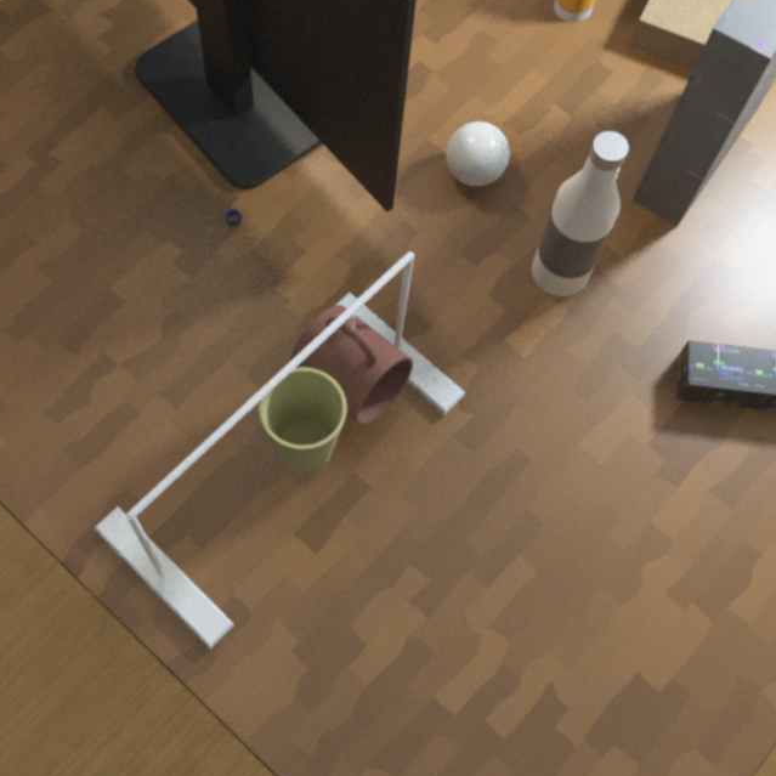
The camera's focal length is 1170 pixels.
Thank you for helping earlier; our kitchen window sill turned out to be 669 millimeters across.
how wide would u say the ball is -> 65 millimeters
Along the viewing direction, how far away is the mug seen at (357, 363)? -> 1041 millimeters
